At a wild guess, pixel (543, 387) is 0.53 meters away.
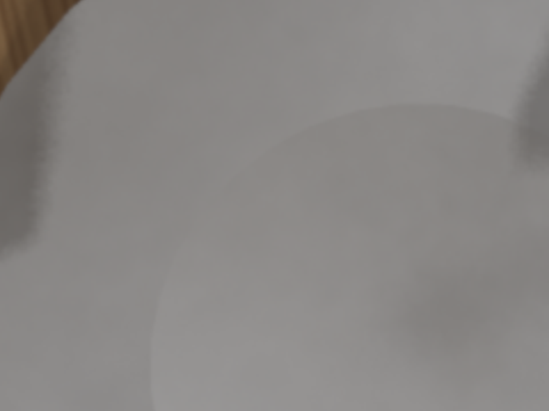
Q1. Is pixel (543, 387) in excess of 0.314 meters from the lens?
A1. nope

